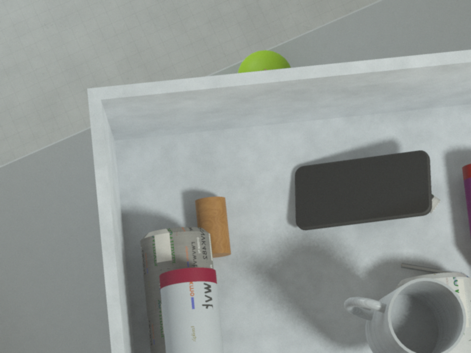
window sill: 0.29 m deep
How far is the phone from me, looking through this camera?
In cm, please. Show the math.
Actual size ~ 15.5 cm
Edge pixels: (295, 198), (430, 181)
Apparent size = sqrt((430 - 295)**2 + (198 - 181)**2) = 136 px
Focal length ~ 2040 px
Distance = focal length * actual size / apparent size = 2040 * 15.5 / 136 = 232.5 cm
